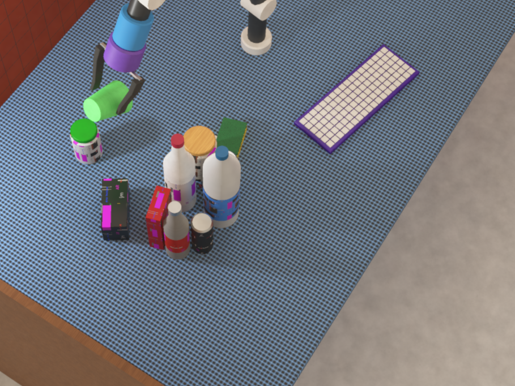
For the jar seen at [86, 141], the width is 0.07 m.
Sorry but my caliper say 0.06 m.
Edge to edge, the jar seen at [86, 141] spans 0.06 m.
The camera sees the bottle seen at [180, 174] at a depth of 2.05 m.
